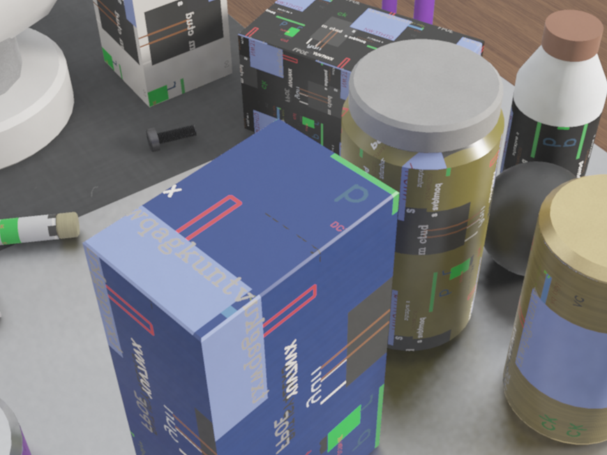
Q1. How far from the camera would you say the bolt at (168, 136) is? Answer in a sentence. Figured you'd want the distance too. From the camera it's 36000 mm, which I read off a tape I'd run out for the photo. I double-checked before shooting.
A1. That 36000 mm doesn't fit this picture. I'd estimate 615 mm.

